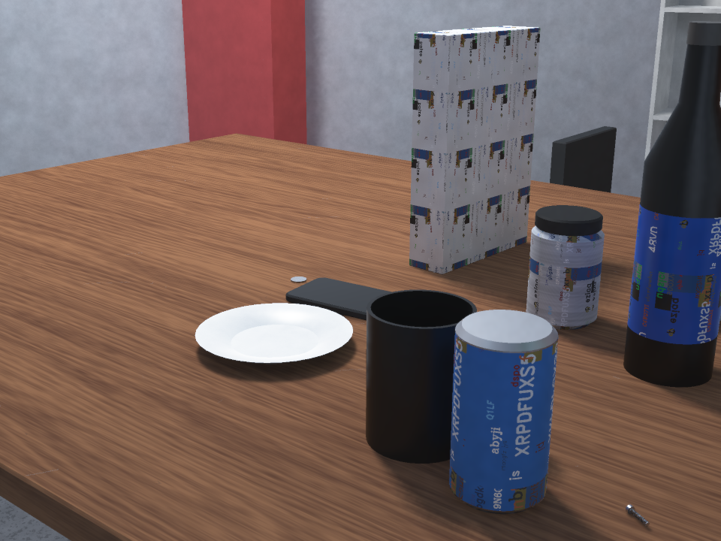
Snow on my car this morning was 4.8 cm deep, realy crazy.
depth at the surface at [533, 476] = 59.5 cm
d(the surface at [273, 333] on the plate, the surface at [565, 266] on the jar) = 29 cm
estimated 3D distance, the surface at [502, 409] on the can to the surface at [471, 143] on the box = 53.7 cm
